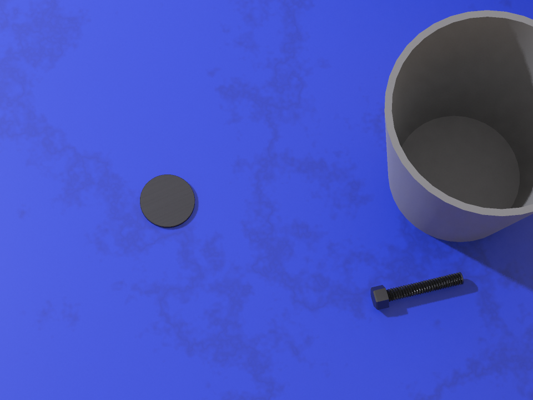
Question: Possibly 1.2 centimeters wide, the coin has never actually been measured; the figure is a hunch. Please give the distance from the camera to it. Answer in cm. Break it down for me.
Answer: True size ≈ 2.5 cm
Edges: (140, 201), (194, 201)
Size in the image = 194 - 140 = 54 px
Focal length ≈ 1490 px
Depth = focal length · true size / size in the image = 1490 · 2.5 / 54 = 69.0 cm
